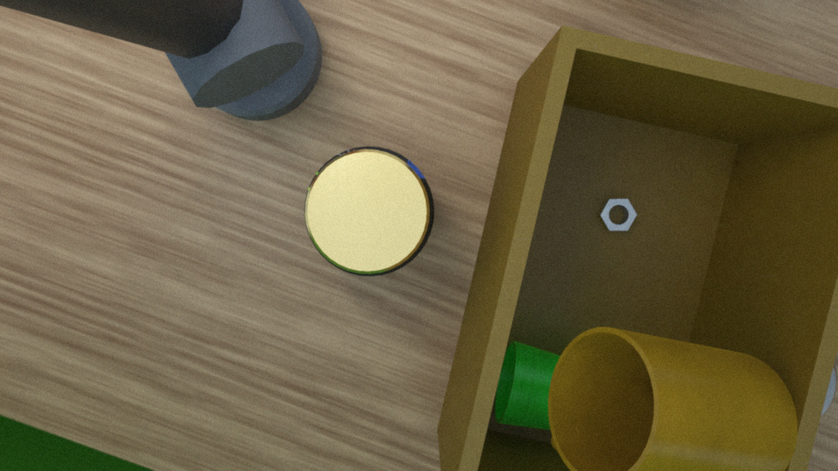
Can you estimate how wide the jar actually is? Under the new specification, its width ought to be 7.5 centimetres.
8.3 centimetres
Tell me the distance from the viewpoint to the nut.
53.9 centimetres
